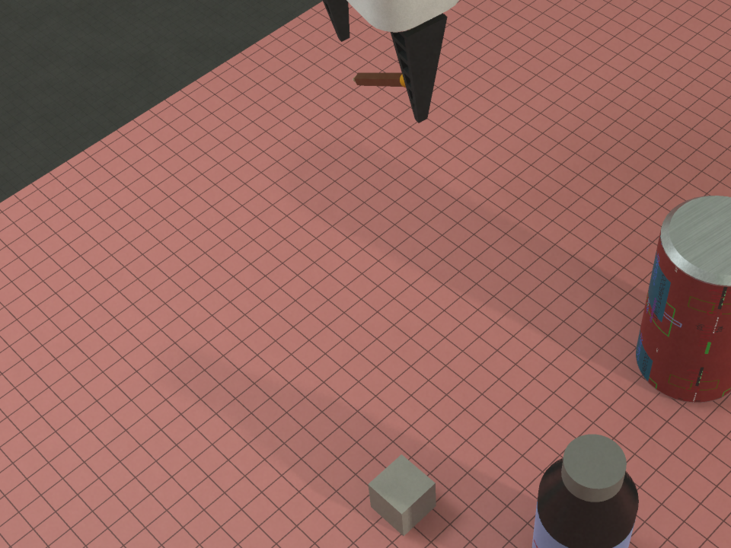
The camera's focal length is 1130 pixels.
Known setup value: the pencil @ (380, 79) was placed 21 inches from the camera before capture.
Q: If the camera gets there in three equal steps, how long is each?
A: 7 inches
